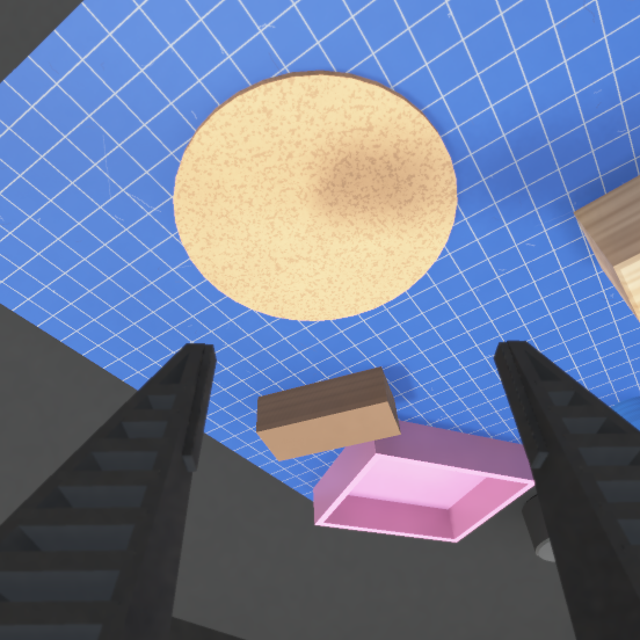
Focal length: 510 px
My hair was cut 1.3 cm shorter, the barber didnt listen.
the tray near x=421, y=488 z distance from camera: 32.7 cm.
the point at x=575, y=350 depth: 24.2 cm.
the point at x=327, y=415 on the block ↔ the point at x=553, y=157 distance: 14 cm.
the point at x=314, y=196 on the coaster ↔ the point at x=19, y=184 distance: 9.9 cm.
